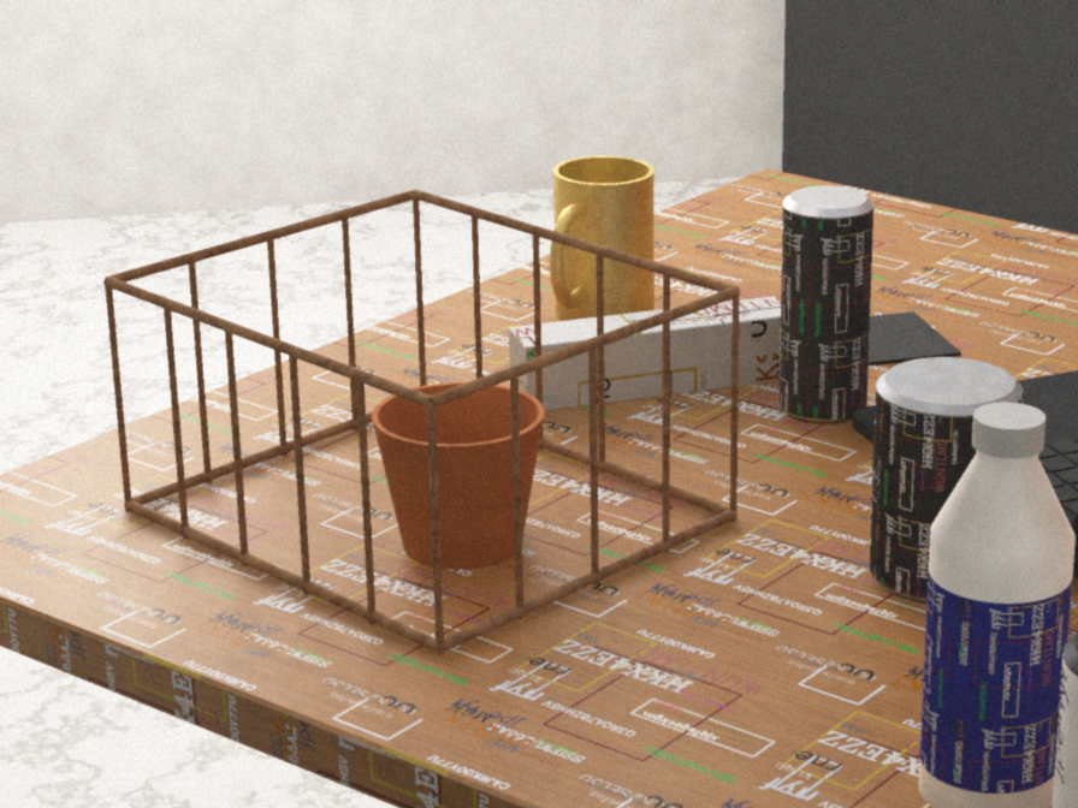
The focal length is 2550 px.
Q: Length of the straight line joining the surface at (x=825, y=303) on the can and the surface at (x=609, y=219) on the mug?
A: approx. 0.21 m
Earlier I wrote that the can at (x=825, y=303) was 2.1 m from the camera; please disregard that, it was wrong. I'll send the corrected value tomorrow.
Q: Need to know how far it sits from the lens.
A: approx. 1.48 m
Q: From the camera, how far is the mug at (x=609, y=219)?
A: approx. 1.63 m
